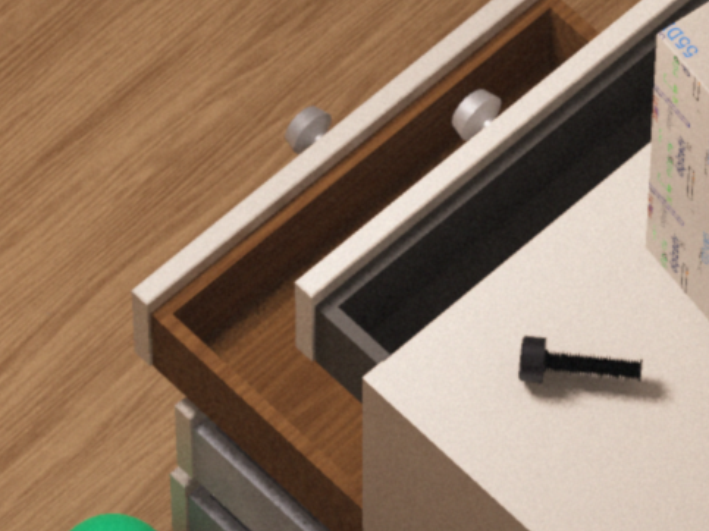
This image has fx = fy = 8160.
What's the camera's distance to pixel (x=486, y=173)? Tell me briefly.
Approximately 4.11 m.
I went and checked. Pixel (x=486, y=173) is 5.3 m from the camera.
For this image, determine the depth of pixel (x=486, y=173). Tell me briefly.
Depth: 5.3 m.
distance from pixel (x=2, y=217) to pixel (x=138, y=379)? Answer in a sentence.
It comes to 0.17 m.
